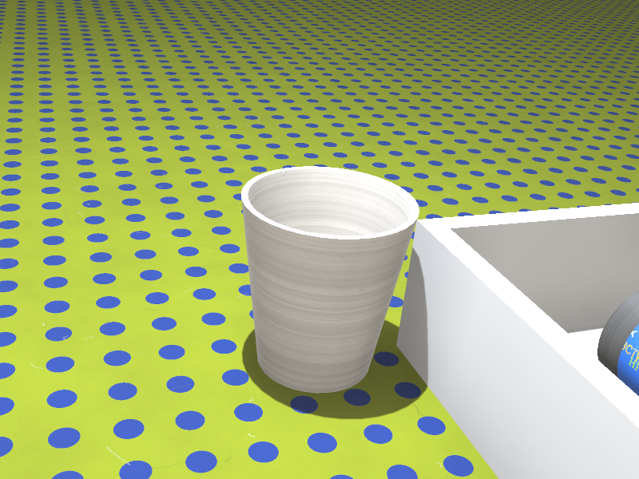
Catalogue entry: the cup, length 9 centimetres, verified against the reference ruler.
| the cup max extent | 9 centimetres |
